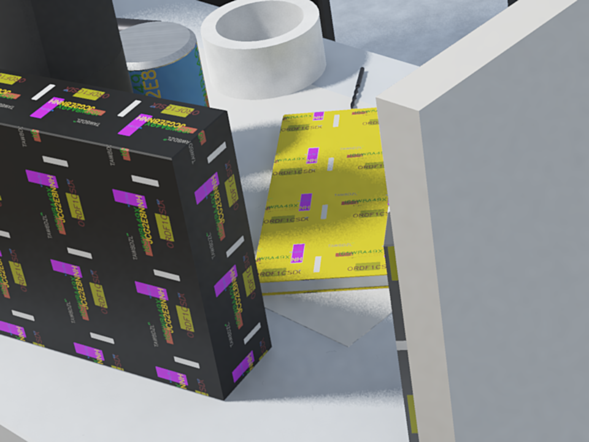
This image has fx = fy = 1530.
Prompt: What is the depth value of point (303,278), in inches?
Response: 40.9 inches

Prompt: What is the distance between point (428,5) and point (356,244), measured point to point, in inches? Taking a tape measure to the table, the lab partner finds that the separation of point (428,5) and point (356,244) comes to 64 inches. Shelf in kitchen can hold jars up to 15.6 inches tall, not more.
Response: 64 inches

